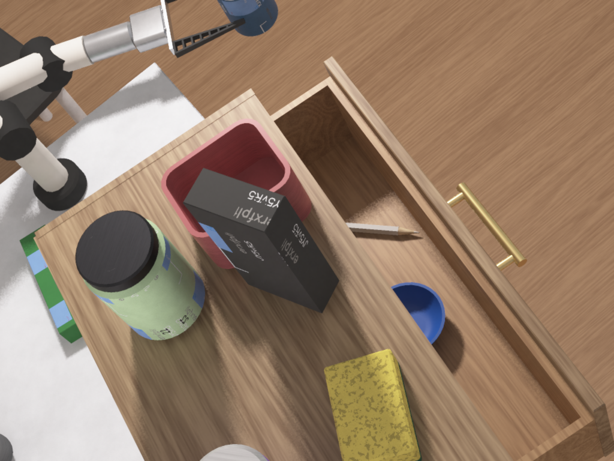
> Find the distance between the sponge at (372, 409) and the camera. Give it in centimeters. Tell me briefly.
The camera is 99 centimetres from the sponge at (372, 409).
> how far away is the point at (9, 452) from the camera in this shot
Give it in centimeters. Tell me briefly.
159.3 centimetres, roughly.
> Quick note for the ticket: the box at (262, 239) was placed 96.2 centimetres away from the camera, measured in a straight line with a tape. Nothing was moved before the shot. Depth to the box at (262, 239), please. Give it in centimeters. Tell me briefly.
You said it's 96.2 centimetres.
